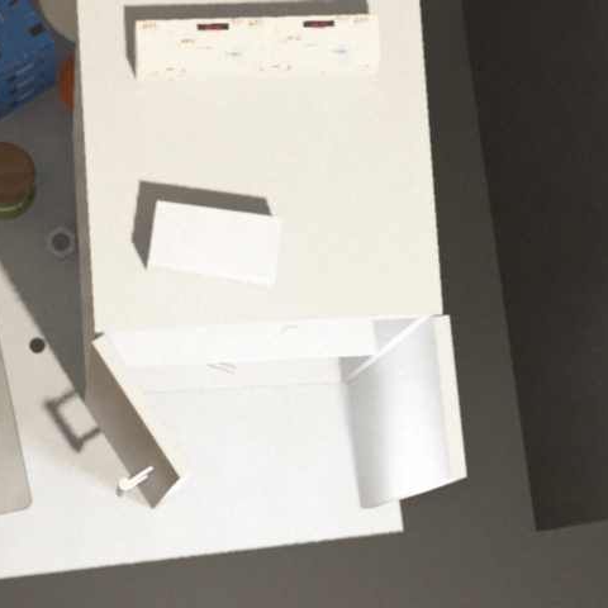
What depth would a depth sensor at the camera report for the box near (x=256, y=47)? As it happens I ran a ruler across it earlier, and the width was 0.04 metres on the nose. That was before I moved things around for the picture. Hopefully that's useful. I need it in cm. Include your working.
True size: about 4.0 cm (your figure)
Edge pixels: (256, 18), (258, 77)
Size in the image = sqrt((258 - 256)^2 + (77 - 18)^2) = 59 px
Focal length: about 2290 px
Distance = focal length * true size / size in the image = 2290 * 4.0 / 59 = 155.3 cm
